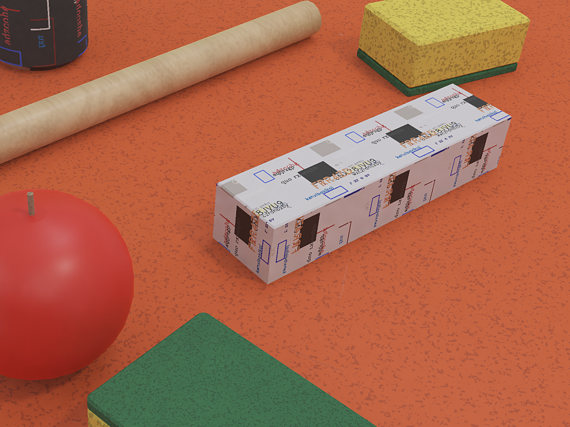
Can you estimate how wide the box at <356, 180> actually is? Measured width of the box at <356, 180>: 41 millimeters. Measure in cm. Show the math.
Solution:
Real size = 4.1 cm (your figure)
There's nothing to calculate: the width is 4.1 cm.
